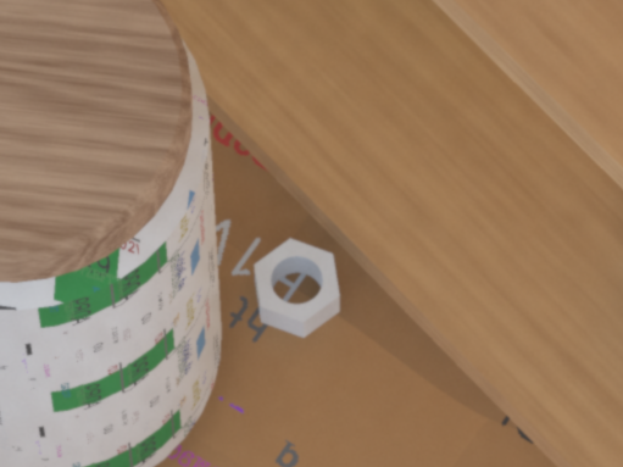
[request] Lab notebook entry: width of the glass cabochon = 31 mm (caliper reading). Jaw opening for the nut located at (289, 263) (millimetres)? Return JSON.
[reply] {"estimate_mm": 19}
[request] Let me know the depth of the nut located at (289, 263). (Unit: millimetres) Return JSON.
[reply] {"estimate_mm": 1123}
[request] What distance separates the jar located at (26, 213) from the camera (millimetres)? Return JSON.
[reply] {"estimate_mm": 975}
